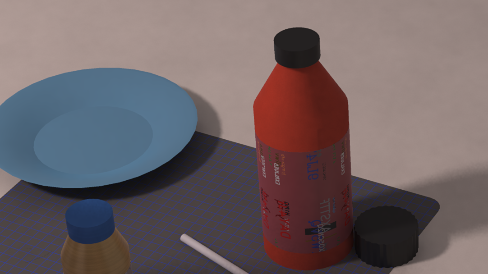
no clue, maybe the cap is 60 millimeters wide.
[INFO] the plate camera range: 1330 millimeters
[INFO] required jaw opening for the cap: 44 millimeters
